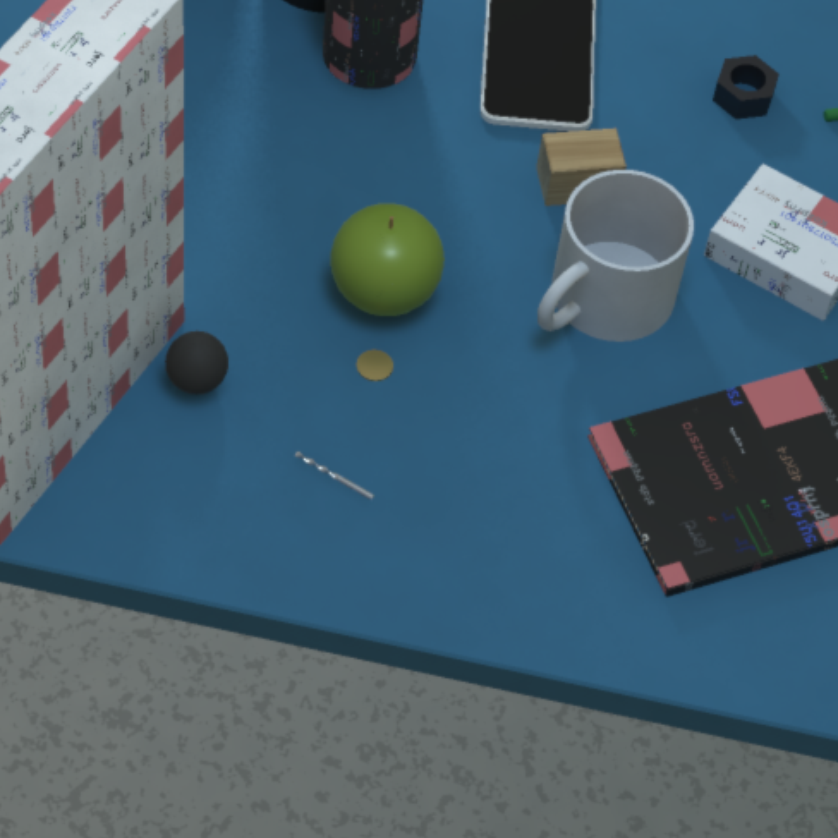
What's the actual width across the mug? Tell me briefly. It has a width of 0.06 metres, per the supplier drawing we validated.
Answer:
For the mug, the width is 0.06 metres.
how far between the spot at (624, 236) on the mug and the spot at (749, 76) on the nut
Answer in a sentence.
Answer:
The vector from the spot at (624, 236) on the mug to the spot at (749, 76) on the nut has a length of 0.13 metres.
